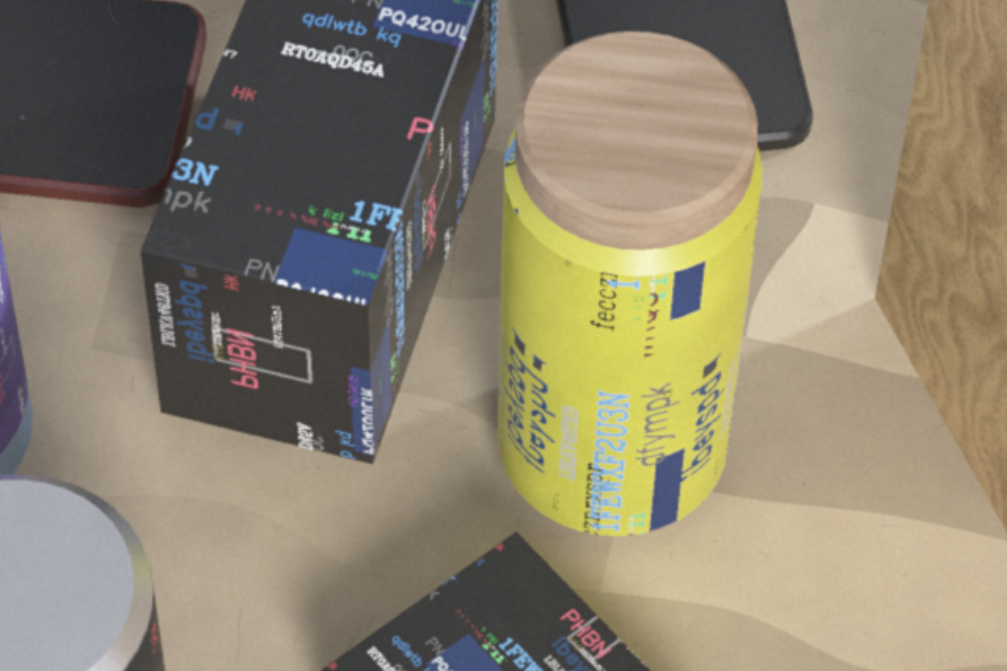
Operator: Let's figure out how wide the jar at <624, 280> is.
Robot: 0.06 metres
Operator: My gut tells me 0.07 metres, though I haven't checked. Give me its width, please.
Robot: 0.06 metres
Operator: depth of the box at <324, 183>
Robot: 0.89 metres
